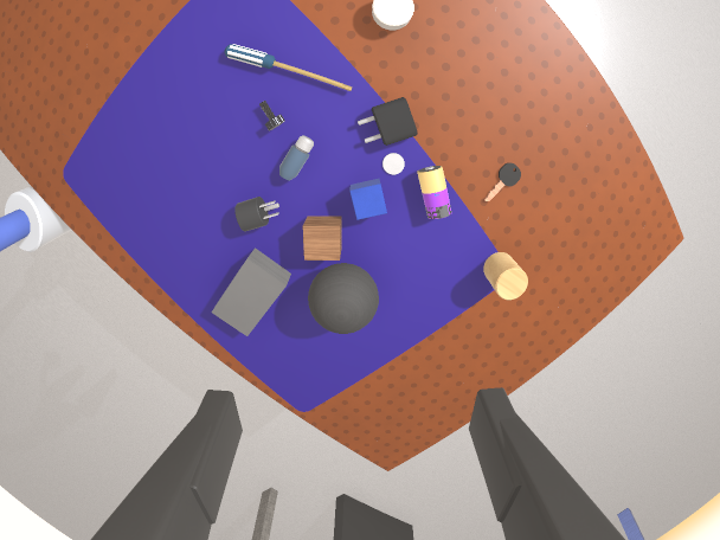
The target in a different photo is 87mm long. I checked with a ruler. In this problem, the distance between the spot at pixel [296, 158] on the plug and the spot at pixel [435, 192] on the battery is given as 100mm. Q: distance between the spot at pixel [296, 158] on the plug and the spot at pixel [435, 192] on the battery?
100mm

